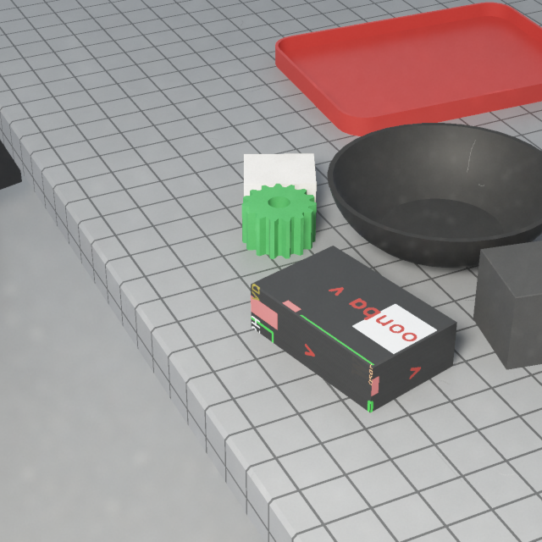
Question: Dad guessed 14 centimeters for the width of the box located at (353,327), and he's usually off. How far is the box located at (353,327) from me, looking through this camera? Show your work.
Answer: Physical span ≈ 6.0 cm
Edge pixels: (316, 373), (385, 277)
Span in the image = √((385 - 316)² + (373 - 277)²) = 118 px
Focal length ≈ 1310 px
Distance from the camera = focal length · physical span / span in the image = 1310 · 6.0 / 118 = 66.6 cm
